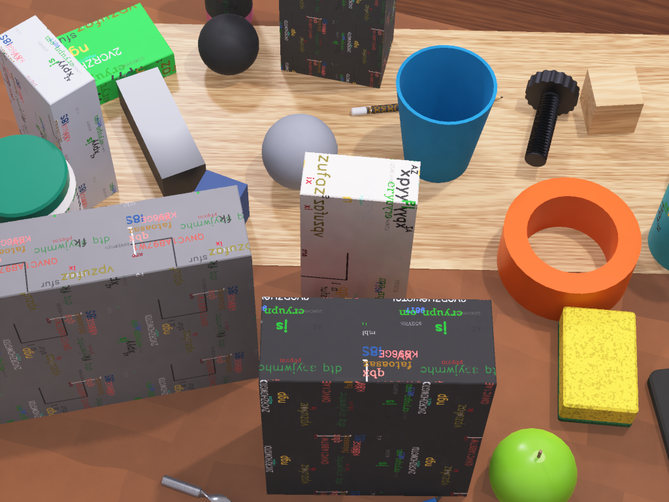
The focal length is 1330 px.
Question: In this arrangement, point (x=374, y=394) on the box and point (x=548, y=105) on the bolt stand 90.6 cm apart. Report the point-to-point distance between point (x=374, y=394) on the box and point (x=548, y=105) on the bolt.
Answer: You said it's 90.6 cm.

